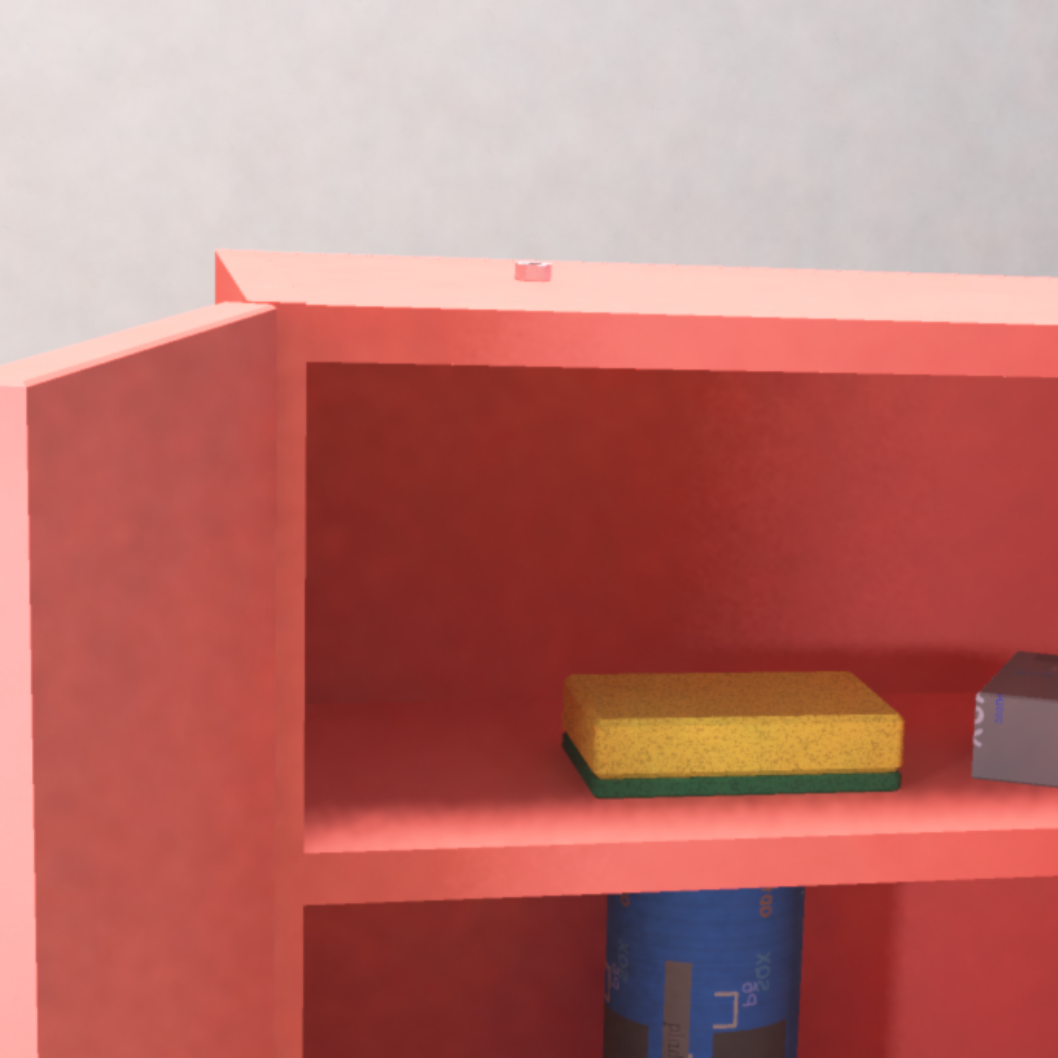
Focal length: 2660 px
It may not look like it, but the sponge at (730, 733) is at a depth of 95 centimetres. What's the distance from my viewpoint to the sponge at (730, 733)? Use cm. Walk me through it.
Depth = 95.0 cm (your figure)
Answer: 95.0 cm
